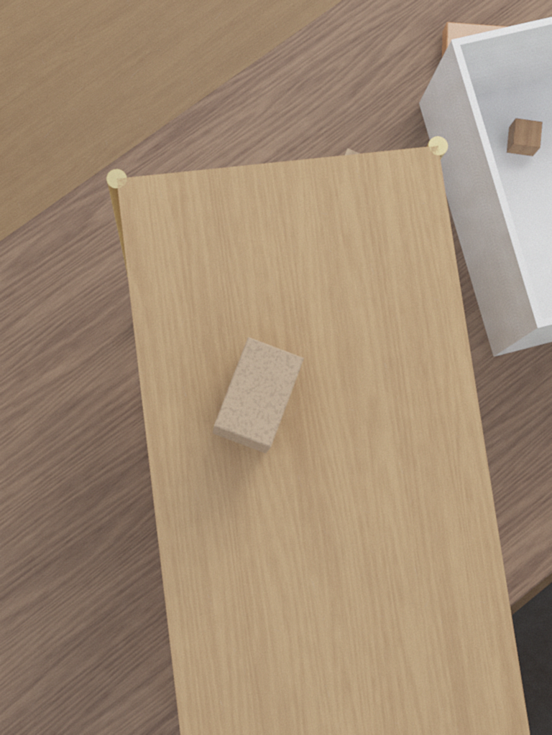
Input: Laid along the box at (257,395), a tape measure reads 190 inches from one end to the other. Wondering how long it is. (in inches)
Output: I think there's been a mix-up: it looks like 2.6 inches, not 190 inches.
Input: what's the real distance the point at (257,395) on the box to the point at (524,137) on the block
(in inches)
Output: ~27 inches.
